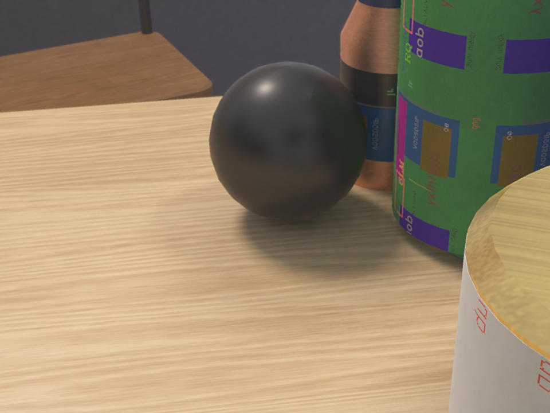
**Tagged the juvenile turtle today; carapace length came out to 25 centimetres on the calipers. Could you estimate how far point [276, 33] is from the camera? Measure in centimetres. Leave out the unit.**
339.3

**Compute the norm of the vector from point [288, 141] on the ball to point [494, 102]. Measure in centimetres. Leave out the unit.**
7.7

